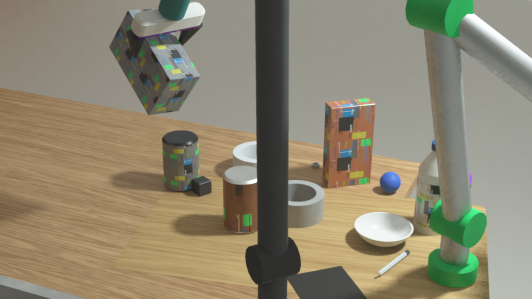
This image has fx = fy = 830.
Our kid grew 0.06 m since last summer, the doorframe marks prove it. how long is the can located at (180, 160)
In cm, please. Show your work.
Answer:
Distance ≈ 169.3 cm
Edges: (179, 130), (182, 192)
Apparent size = √((182 − 179)² + (192 − 130)²) = 62 px
Physical size = distance × apparent size / focal length = 169.3 × 62 / 830 = 12.6 cm
